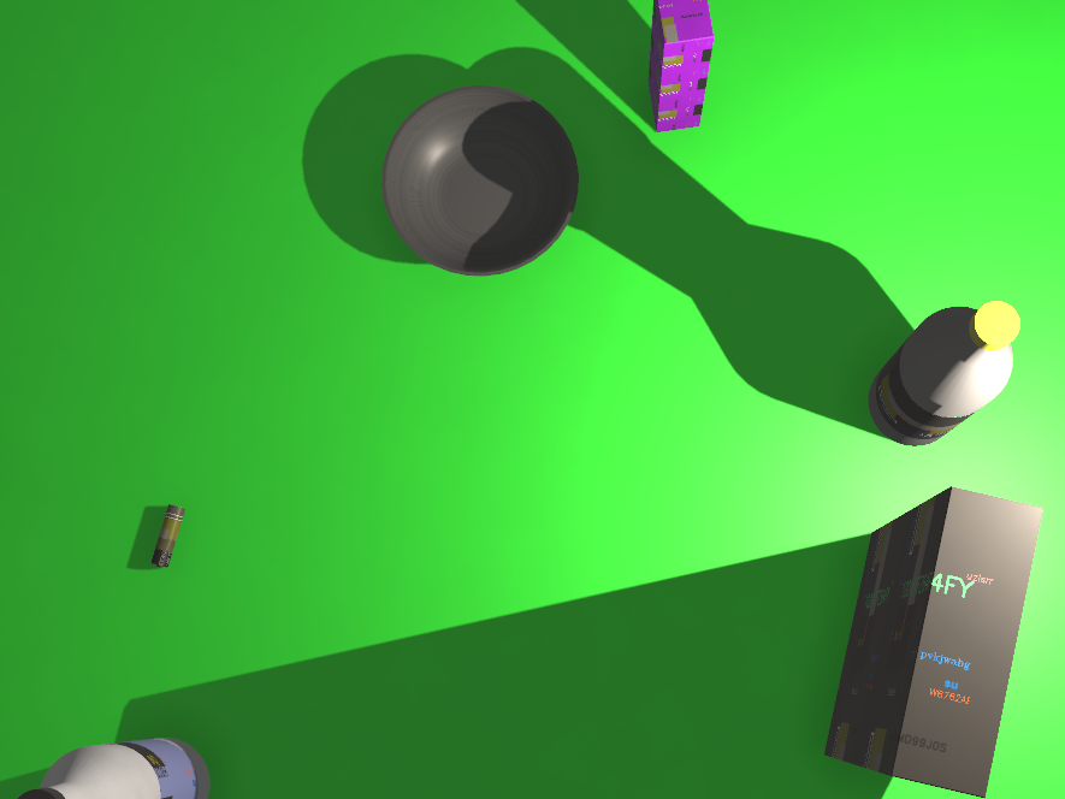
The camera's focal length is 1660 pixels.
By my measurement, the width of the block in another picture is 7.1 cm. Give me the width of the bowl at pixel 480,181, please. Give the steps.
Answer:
Distance from the camera: about 137.1 cm
Edges: (382, 181), (578, 181)
Size in the image = 578 - 382 = 196 px
True size = distance from the camera * size in the image / focal length = 137.1 * 196 / 1660 = 16.2 cm
